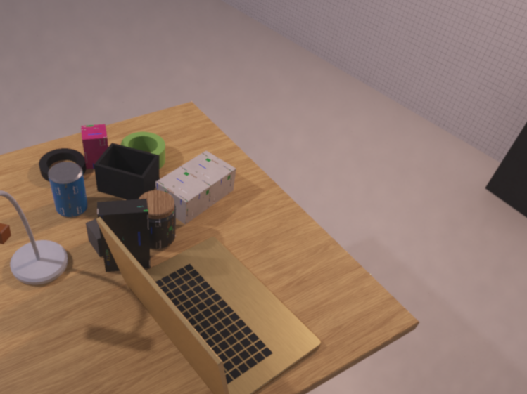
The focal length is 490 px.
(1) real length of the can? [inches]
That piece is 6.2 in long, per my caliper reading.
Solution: 6.2
